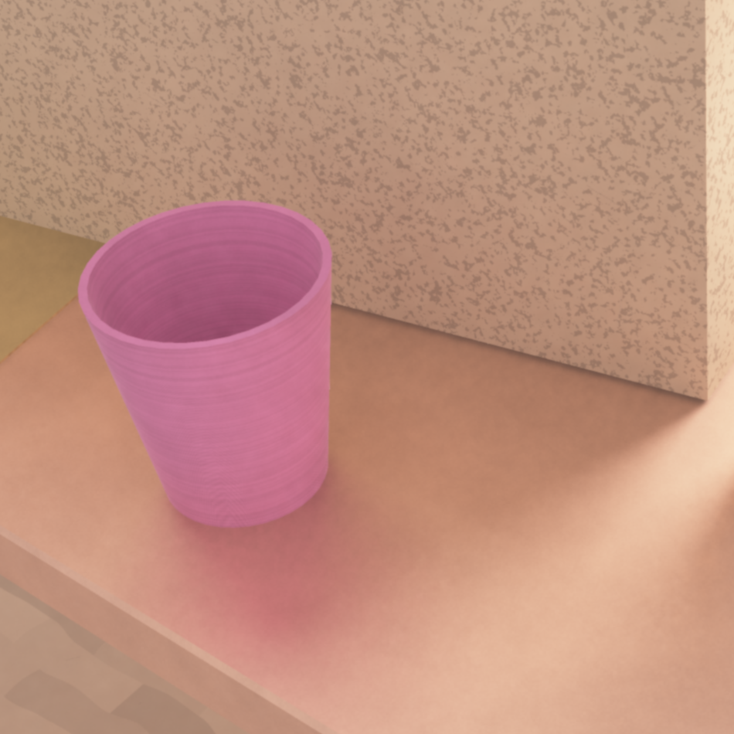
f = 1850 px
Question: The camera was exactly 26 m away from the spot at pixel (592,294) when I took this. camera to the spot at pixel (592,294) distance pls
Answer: Roughly 26 inches. The 26 m figure must have the wrong number or unit.

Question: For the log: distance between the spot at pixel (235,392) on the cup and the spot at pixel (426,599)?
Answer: 3.6 inches

